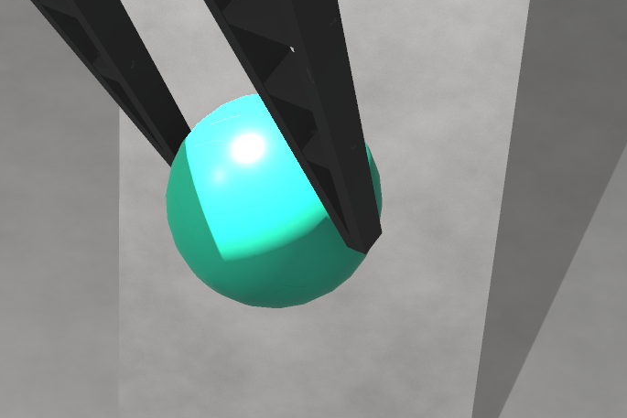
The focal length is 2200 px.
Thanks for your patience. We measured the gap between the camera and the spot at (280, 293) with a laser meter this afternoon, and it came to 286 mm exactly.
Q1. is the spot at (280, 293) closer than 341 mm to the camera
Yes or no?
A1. yes

